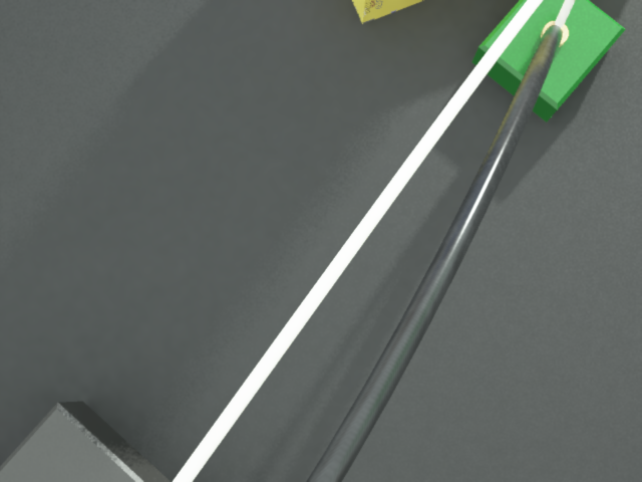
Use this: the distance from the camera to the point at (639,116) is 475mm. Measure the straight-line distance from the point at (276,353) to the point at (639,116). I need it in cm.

29 centimeters.

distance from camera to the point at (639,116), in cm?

47.5 centimeters.

